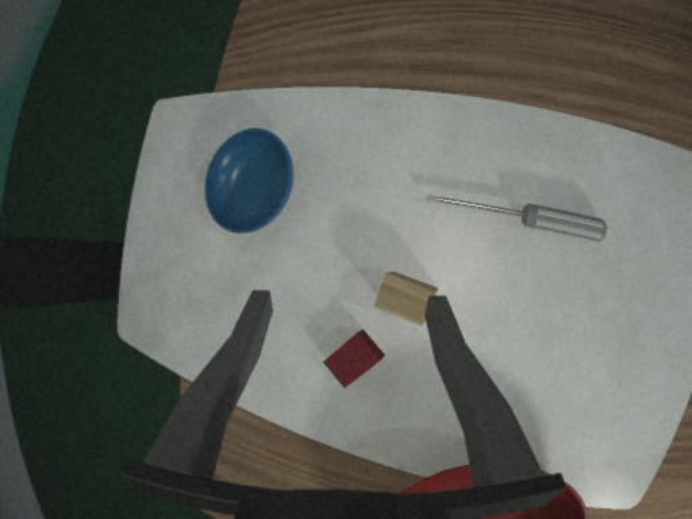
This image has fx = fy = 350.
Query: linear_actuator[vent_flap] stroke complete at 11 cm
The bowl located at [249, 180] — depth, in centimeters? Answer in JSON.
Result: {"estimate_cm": 32.9}
